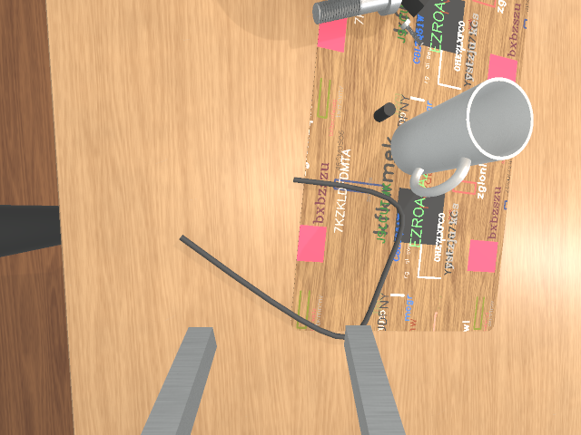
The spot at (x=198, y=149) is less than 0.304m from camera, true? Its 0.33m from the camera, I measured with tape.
No
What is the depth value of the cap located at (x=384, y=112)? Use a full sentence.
The distance from the camera to the cap located at (x=384, y=112) is 0.349m.
